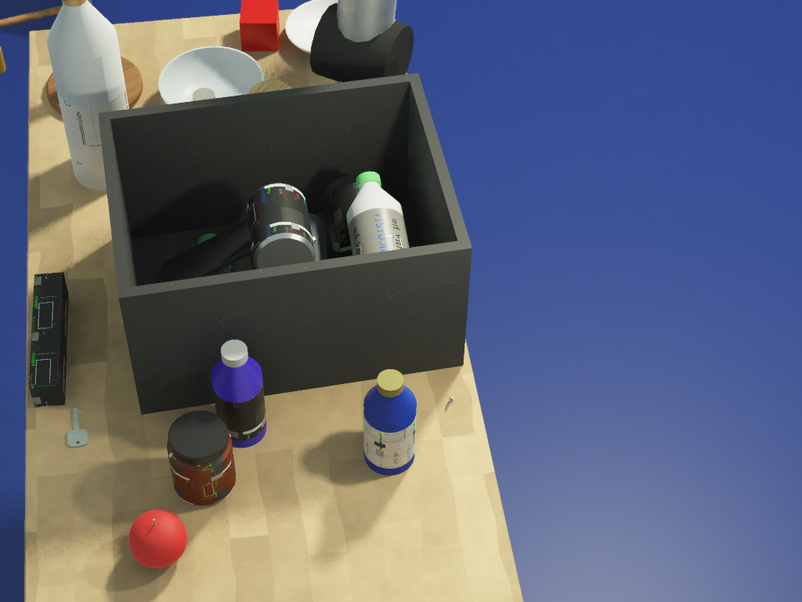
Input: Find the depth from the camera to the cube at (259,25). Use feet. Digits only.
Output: 7.4
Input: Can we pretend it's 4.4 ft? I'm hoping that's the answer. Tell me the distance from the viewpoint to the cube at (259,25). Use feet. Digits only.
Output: 7.4
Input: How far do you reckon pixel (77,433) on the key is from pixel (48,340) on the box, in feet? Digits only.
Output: 0.4
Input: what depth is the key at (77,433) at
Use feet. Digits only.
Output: 6.1
